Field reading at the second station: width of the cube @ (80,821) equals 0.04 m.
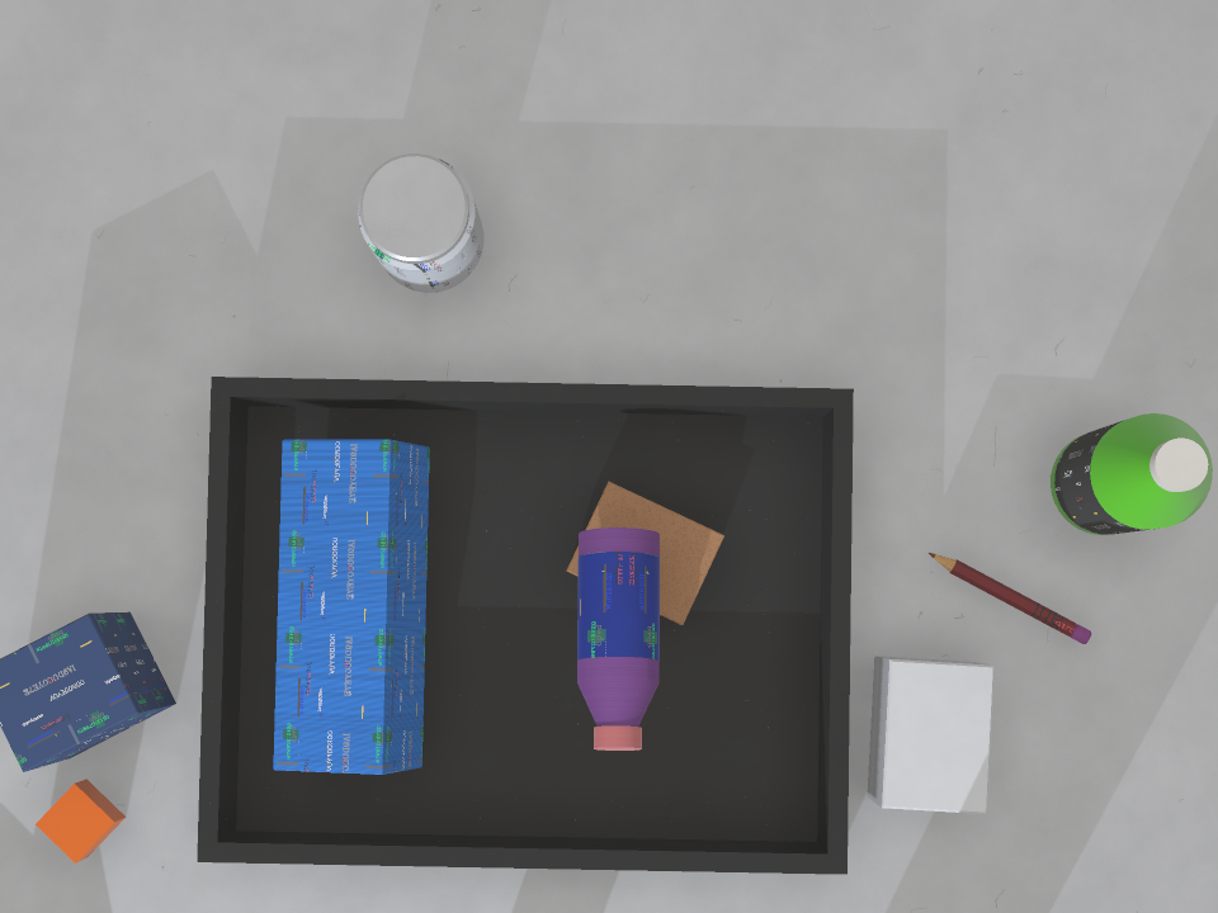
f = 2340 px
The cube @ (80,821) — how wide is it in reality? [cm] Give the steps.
True size: about 4.0 cm (as stated)
No estimate is needed, so the answer is 4.0 cm.
